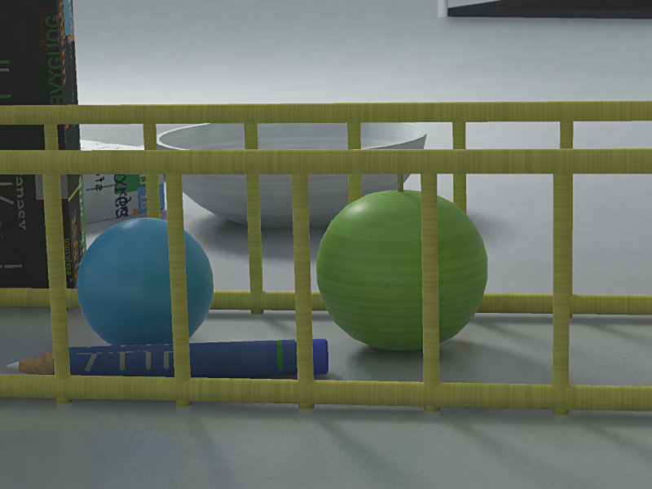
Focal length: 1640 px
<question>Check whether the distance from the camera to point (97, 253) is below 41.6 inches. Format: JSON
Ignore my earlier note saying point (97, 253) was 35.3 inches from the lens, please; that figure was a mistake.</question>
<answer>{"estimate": true}</answer>
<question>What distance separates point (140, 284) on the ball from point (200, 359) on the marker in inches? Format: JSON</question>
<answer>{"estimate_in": 1.6}</answer>
